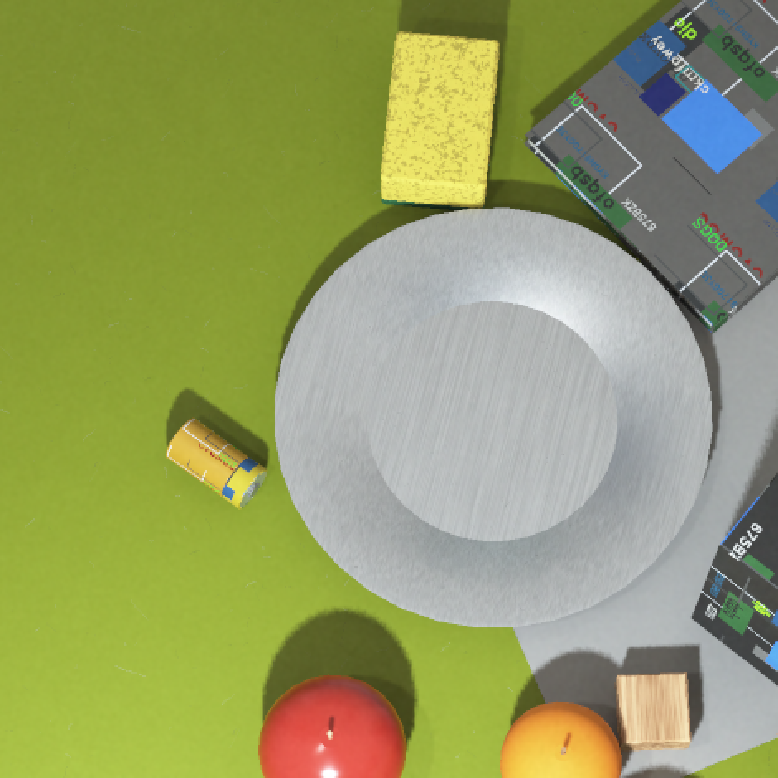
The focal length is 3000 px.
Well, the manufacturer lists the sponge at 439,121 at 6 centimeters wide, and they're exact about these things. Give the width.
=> 6 centimeters
